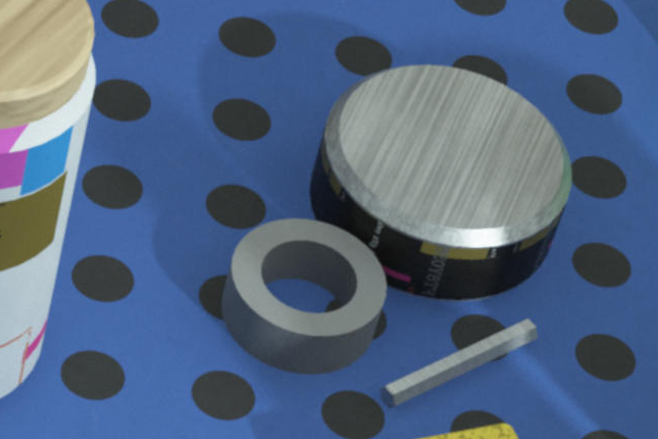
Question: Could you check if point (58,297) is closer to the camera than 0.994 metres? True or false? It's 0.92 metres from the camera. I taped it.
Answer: True

